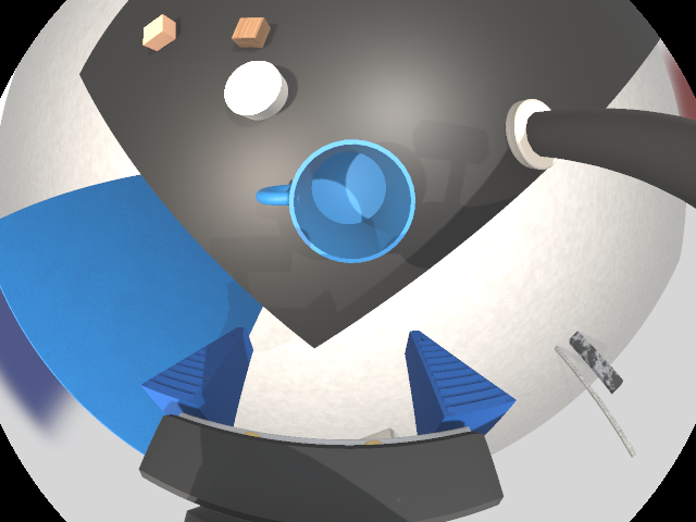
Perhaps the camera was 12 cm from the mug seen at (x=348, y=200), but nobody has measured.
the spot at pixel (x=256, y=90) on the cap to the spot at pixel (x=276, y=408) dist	186 cm
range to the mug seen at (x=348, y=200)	24 cm
